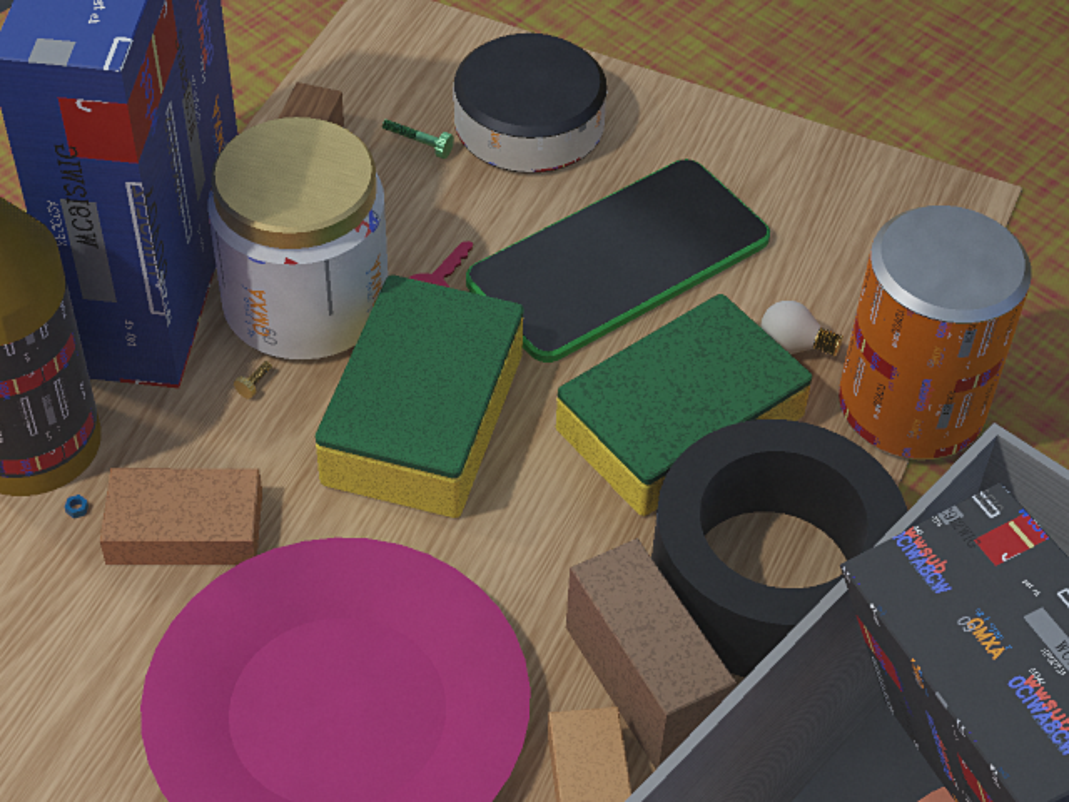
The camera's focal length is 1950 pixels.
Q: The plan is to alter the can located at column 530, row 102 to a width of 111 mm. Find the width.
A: 82 mm.
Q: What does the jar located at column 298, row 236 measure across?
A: 82 mm.
